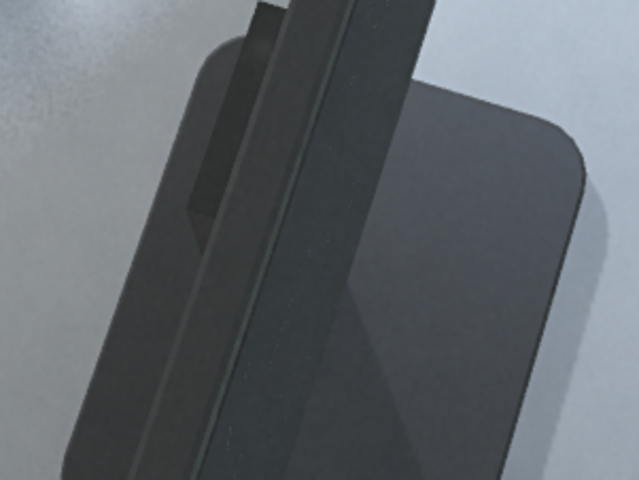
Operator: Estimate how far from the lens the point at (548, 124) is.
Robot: 654 millimetres
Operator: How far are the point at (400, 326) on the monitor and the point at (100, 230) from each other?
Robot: 132 millimetres
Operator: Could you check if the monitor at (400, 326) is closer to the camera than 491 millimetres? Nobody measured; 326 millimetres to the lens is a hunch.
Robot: Nope
